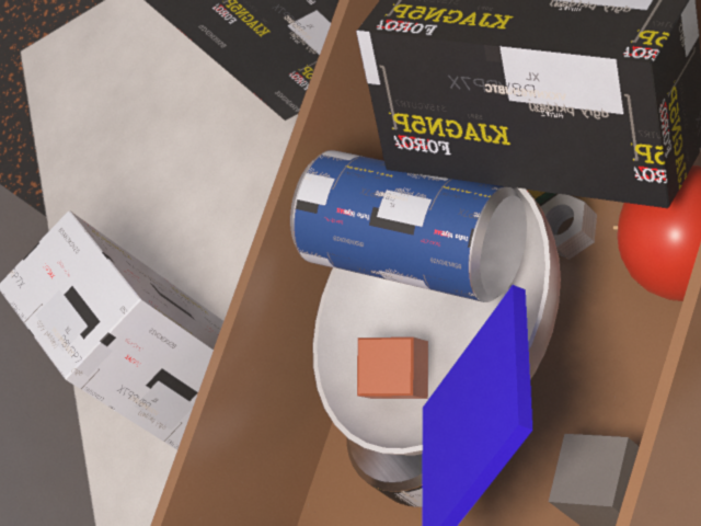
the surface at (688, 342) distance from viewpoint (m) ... 1.27
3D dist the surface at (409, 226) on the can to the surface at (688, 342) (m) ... 0.19
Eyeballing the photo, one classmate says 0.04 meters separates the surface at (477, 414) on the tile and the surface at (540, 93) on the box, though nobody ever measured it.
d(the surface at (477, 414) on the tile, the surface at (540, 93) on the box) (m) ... 0.17
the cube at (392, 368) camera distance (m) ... 1.41
